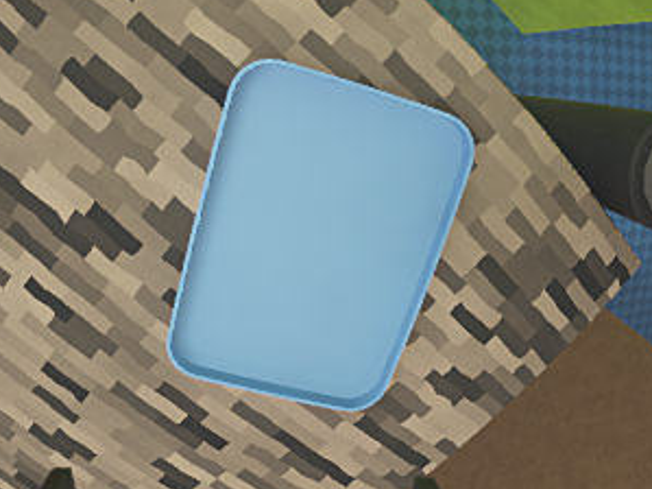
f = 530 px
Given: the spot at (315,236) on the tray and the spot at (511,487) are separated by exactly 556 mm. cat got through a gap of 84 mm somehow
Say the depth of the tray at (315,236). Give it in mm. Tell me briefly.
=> The camera is 345 mm from the tray at (315,236).
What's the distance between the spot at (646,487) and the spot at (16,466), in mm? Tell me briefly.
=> It comes to 670 mm.
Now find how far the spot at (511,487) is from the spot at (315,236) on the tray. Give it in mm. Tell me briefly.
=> It's 556 mm.
